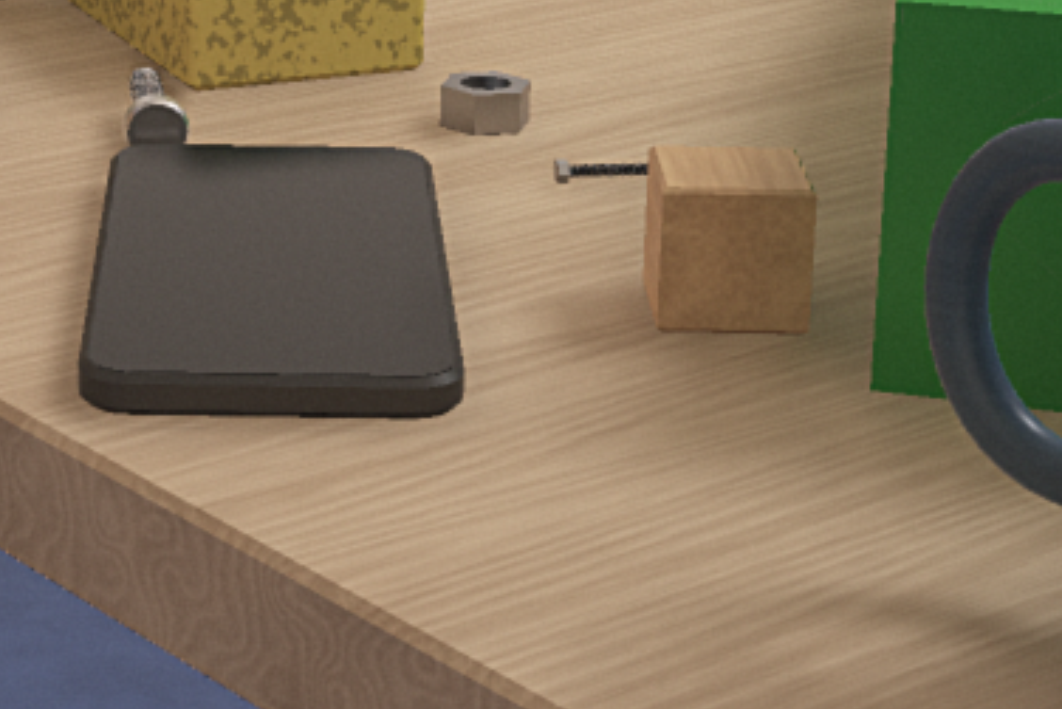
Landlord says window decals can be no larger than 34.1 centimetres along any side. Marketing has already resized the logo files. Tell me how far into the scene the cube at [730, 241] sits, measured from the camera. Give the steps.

True size: about 3.2 cm
Edges: (645, 240), (812, 240)
Size in the image = 812 - 645 = 167 px
Focal length: about 3250 px
Distance = focal length * true size / size in the image = 3250 * 3.2 / 167 = 62.3 cm
